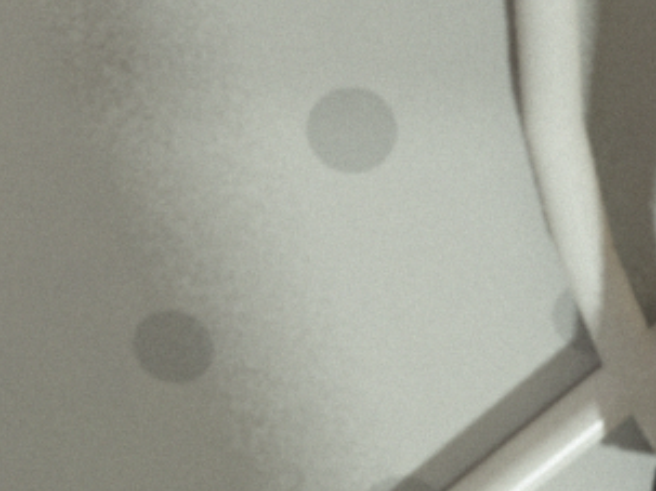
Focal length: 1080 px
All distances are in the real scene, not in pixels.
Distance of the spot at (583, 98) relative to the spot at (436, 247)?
2 cm
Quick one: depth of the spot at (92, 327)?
11.5 cm
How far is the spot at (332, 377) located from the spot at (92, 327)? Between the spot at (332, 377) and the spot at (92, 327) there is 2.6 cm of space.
2.6 cm
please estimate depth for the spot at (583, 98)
10.1 cm
